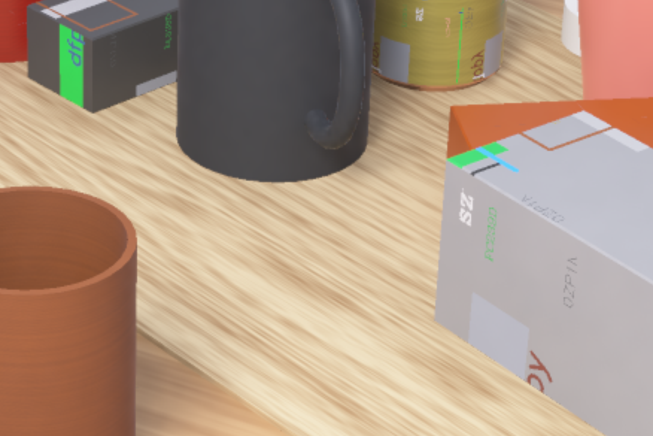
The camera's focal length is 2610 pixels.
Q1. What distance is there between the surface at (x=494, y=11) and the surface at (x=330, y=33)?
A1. About 121 mm

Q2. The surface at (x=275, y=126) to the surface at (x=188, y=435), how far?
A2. About 188 mm

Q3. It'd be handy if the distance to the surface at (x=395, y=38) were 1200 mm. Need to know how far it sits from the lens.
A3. About 1157 mm

